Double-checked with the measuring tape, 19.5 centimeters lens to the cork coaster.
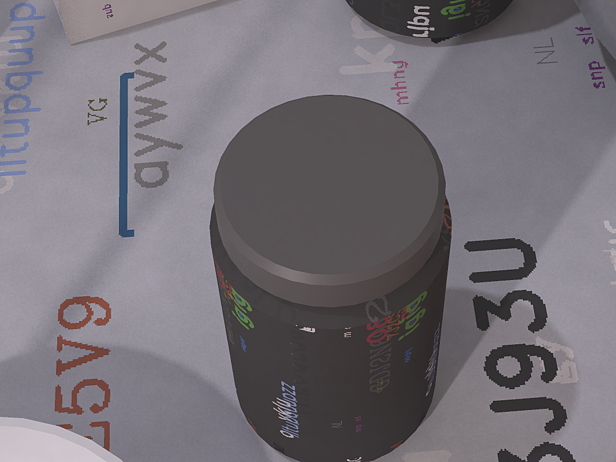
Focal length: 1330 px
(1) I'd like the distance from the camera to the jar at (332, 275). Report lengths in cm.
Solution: Roughly 33.6 cm.
